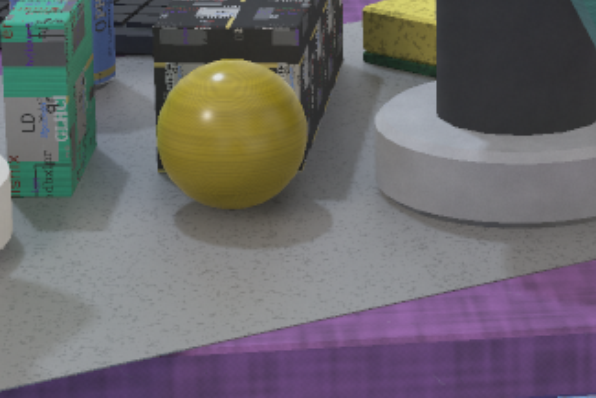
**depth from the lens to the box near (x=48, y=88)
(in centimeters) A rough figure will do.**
108 cm

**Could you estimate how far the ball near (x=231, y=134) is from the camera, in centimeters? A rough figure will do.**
104 cm

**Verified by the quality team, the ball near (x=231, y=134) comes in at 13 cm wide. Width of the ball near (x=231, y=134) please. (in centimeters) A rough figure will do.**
13 cm

